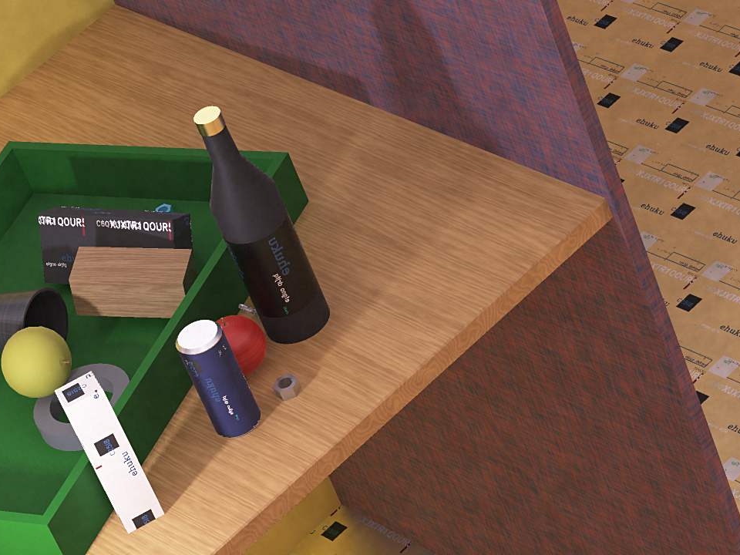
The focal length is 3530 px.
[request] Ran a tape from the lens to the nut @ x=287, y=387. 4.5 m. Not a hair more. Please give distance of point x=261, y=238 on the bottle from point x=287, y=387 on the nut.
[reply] approximately 0.2 m
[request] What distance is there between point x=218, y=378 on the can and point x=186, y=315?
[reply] approximately 0.18 m
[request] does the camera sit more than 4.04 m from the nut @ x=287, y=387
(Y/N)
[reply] Y
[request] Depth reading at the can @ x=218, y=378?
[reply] approximately 4.39 m
